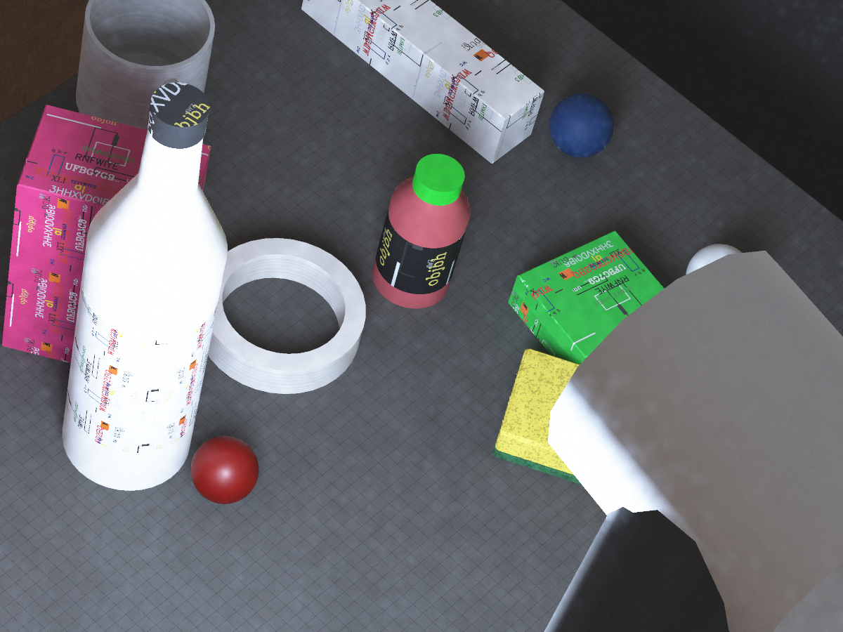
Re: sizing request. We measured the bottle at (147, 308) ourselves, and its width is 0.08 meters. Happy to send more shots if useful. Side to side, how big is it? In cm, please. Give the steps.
Actual size ≈ 8.0 cm (from the question)
So the width is 8.0 cm.
